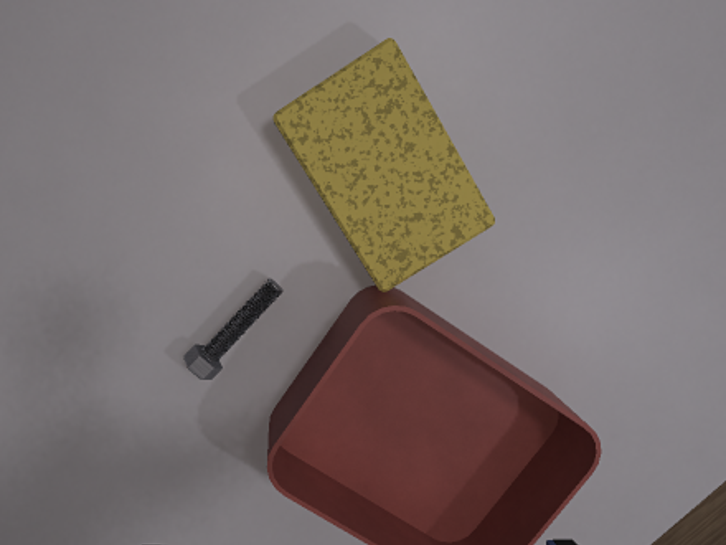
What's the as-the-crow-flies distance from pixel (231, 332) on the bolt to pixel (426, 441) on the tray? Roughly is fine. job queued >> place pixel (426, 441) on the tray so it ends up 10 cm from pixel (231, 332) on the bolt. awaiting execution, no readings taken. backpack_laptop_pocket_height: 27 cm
~14 cm

